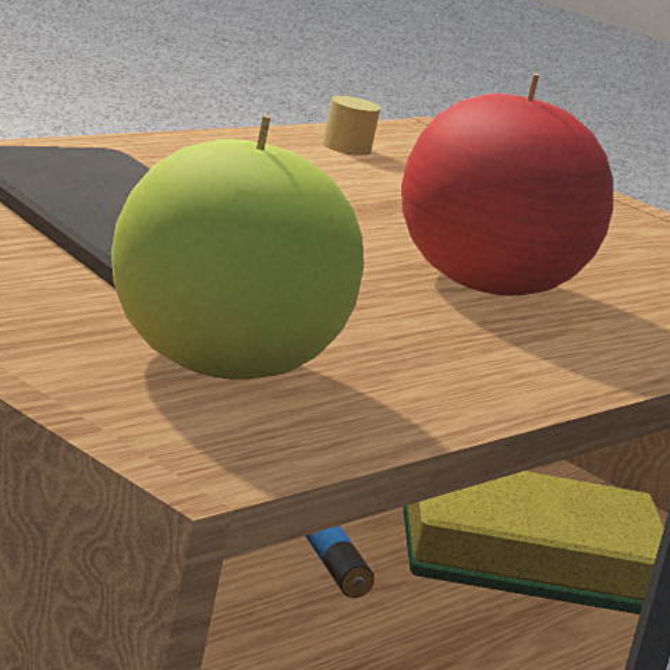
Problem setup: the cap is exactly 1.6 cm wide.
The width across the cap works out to 1.6 cm.
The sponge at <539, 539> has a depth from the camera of 56.3 cm.
